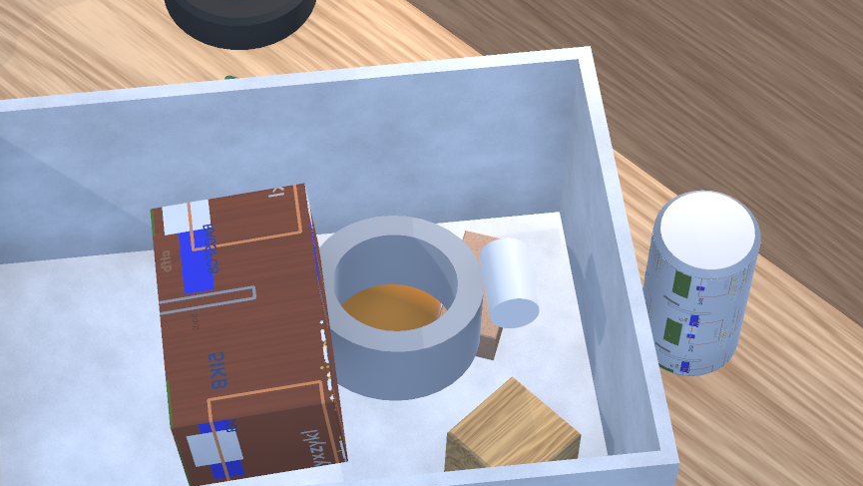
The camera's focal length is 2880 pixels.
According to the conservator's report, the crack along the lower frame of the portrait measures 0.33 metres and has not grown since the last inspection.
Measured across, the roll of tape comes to 0.09 metres.
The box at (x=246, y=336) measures 0.1 metres across.
